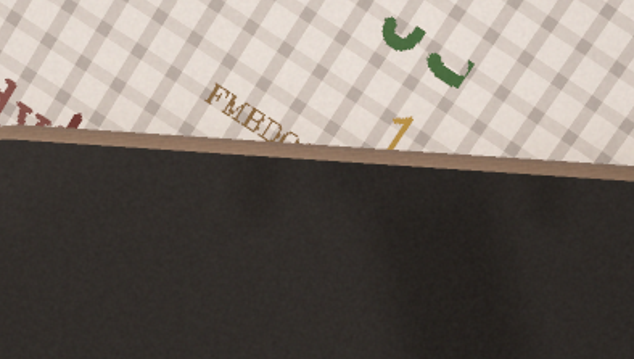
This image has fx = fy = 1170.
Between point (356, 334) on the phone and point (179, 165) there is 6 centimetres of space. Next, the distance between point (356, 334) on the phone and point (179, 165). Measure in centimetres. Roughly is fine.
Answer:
6 centimetres
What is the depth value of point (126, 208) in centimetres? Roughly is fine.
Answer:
28 centimetres
